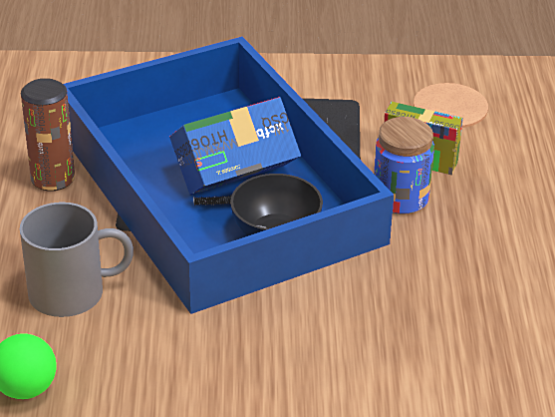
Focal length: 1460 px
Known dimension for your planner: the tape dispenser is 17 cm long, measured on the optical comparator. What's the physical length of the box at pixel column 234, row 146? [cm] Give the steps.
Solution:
Distance ≈ 176.8 cm
Endpoints: (178, 162), (290, 127)
Apparent size = √((290 − 178)² + (162 − 127)²) = 117 px
Actual size = distance × apparent size / focal length = 176.8 × 117 / 1460 = 14.2 cm
